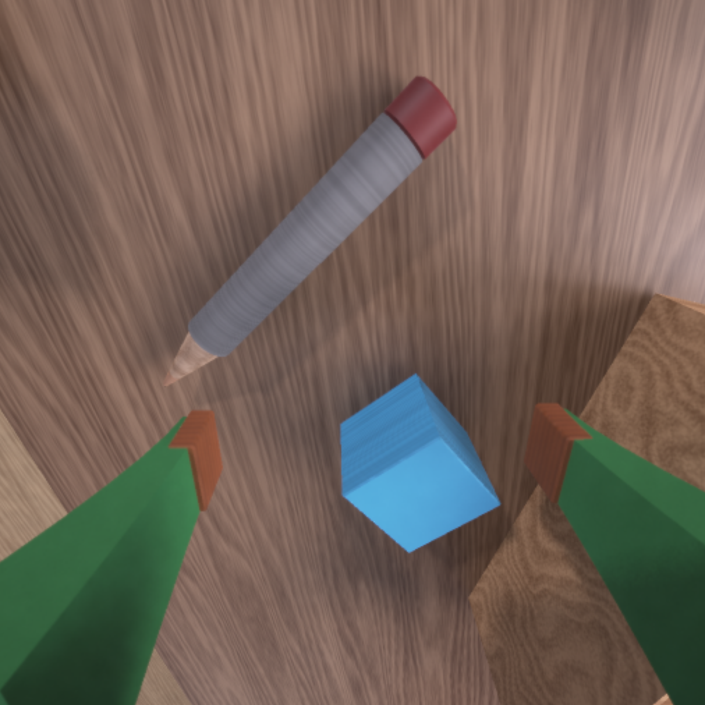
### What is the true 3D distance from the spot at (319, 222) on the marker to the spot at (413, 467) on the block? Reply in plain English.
My estimate is 3.2 inches.

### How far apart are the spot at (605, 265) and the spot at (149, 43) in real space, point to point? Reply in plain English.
I get 6.3 inches.

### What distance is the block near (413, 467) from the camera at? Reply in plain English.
5 inches, roughly.

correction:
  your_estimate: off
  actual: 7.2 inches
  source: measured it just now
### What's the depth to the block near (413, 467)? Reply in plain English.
From what you told me, 7.2 inches.

